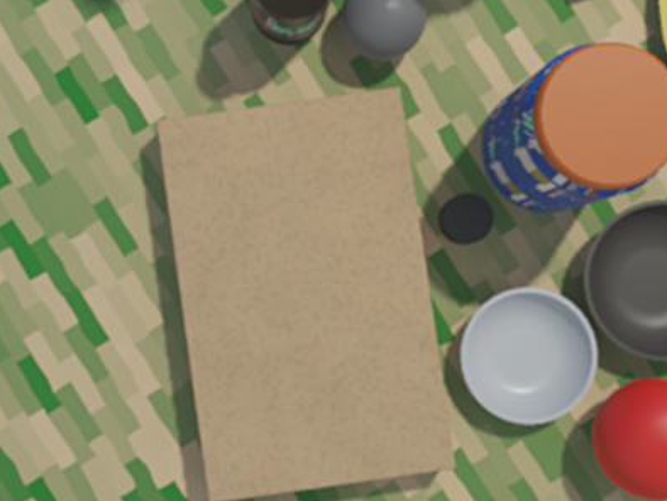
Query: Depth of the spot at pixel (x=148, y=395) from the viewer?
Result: Roughly 74.9cm.
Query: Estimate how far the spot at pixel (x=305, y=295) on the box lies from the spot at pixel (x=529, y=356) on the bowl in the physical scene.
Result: Roughly 16.1cm.
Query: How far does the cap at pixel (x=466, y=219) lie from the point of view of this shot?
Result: Roughly 74.7cm.
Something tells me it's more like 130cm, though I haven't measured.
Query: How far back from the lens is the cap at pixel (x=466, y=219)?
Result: Roughly 74.7cm.
